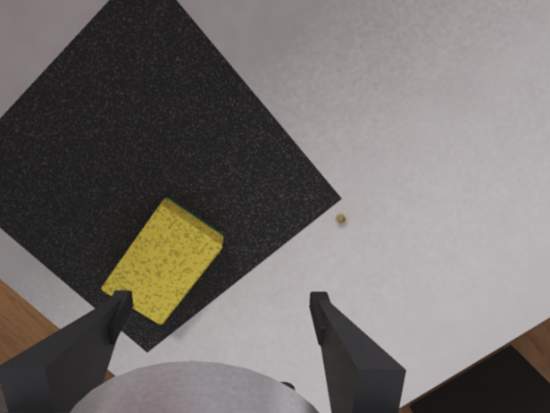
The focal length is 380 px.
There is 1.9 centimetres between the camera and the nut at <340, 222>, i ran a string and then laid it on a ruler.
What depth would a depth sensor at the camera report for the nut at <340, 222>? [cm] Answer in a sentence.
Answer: It looks closer to 40.1 centimetres, so I'd double-check that 1.9 centimetres.
